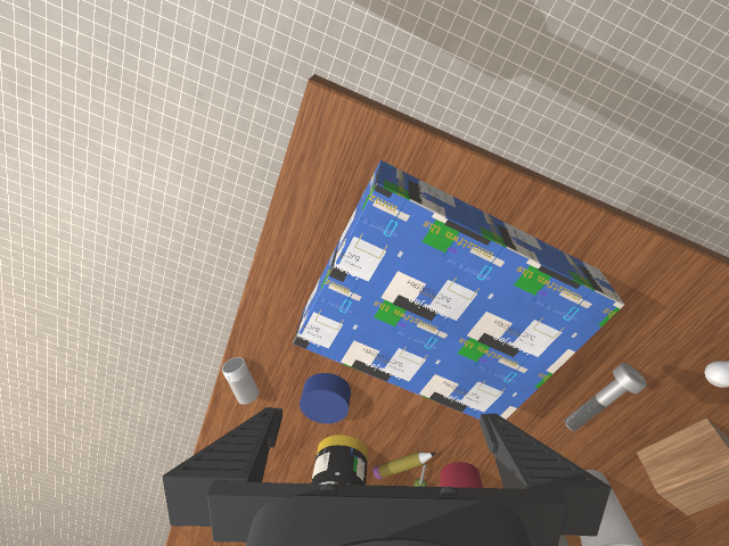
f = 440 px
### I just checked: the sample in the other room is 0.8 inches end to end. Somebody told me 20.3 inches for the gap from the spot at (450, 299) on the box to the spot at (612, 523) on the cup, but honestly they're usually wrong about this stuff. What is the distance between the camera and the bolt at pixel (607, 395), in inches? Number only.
18.2

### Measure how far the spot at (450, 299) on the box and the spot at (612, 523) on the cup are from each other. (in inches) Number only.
14.1

